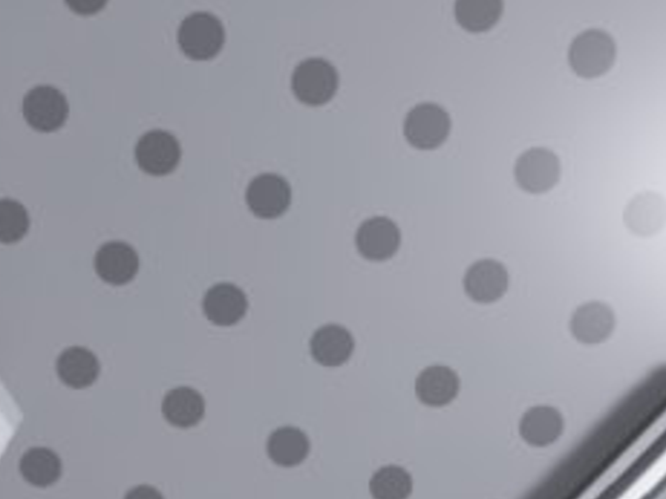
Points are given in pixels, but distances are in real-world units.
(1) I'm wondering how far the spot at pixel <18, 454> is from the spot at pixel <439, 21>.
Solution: Around 17.2 centimetres
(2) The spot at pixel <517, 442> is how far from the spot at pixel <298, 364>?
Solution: Around 6.9 centimetres
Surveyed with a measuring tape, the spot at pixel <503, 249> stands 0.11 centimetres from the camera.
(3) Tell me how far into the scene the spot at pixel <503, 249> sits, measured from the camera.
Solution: 0.11 centimetres can't be right. It looks like about 24.4 centimetres.
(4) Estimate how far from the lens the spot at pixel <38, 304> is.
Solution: Around 22.5 centimetres
